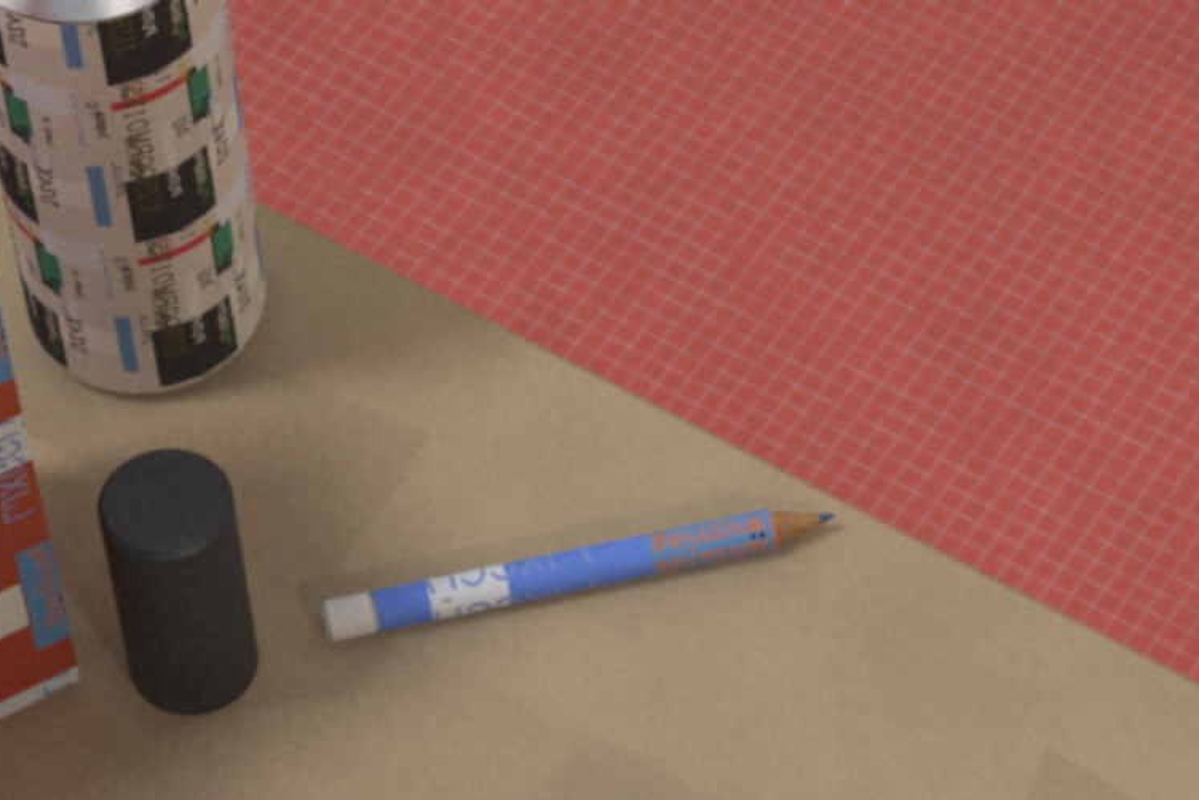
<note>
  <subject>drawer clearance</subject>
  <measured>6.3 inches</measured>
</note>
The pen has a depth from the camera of 40.2 inches.
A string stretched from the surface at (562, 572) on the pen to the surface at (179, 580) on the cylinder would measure 3.7 inches.
